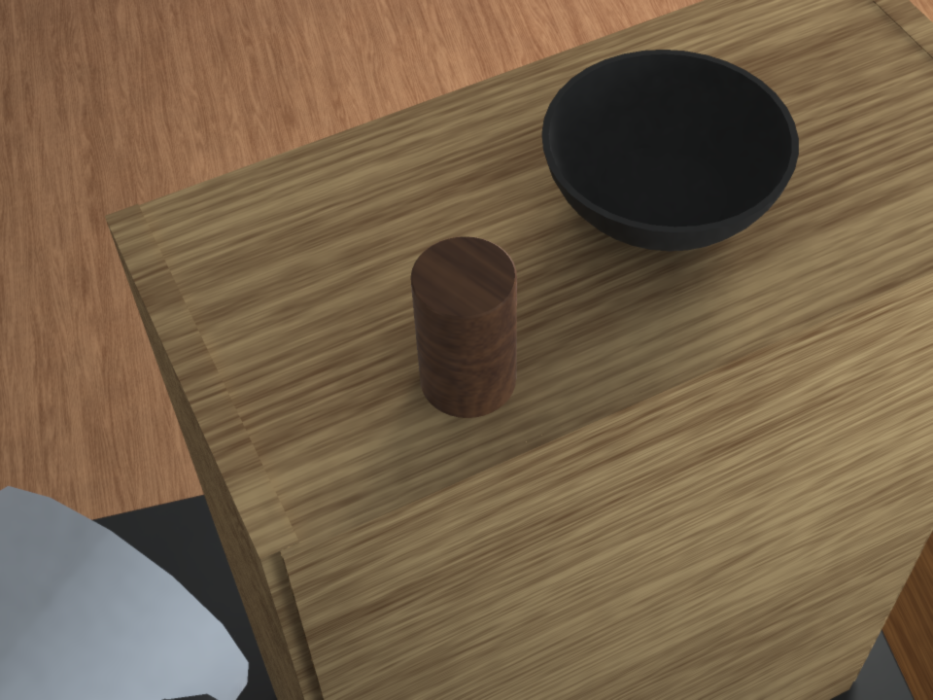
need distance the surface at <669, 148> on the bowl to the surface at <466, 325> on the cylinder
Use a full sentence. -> The vector from the surface at <669, 148> on the bowl to the surface at <466, 325> on the cylinder has a length of 7 inches.
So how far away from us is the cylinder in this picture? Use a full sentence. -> Along the camera's viewing axis, the cylinder is 19.2 inches out.
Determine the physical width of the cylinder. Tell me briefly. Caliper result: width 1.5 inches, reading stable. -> In reality, the cylinder is 1.5 inches wide.
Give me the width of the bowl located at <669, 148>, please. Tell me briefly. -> In reality, the bowl located at <669, 148> is 4.2 inches wide.
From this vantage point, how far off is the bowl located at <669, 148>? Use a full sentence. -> The range from the camera to the bowl located at <669, 148> is 24.7 inches.
